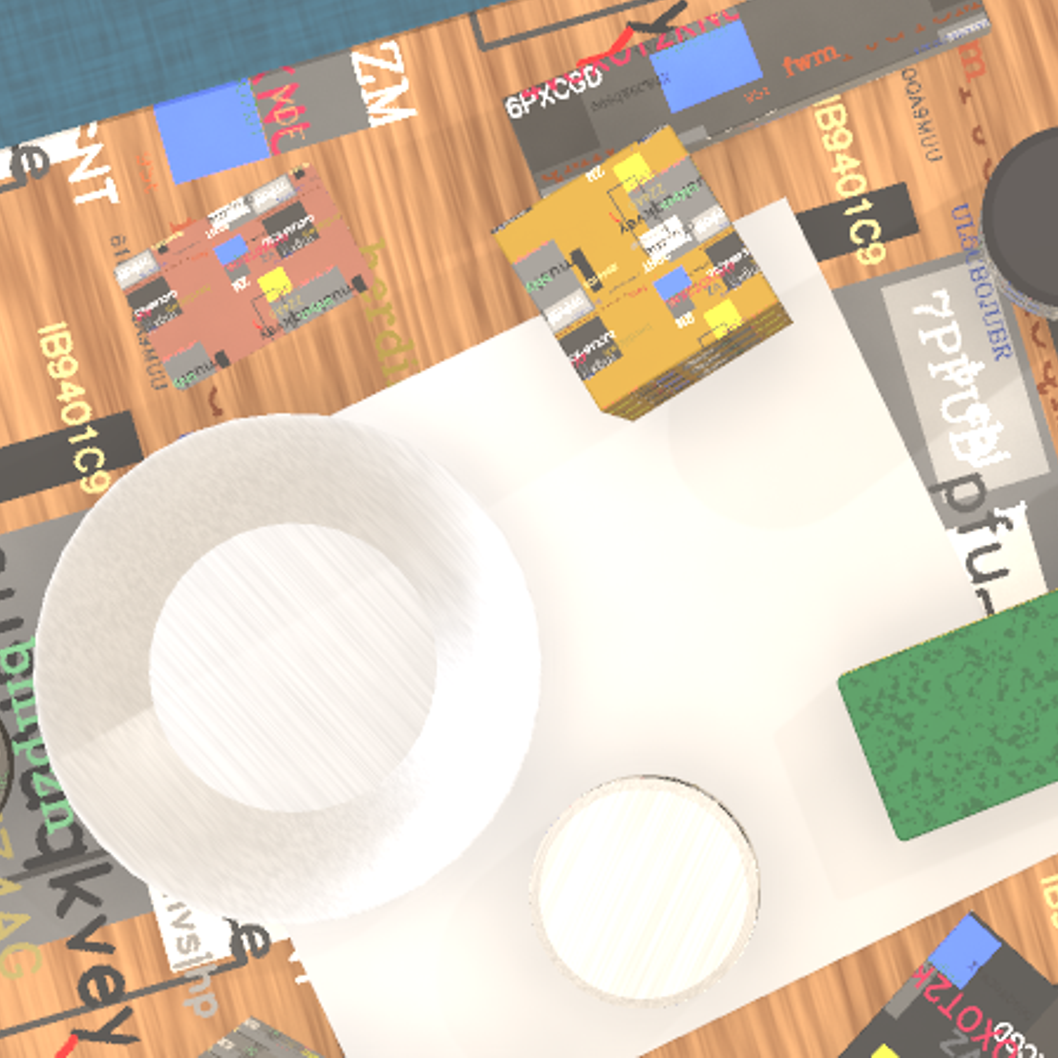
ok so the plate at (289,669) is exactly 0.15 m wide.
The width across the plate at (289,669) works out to 0.15 m.
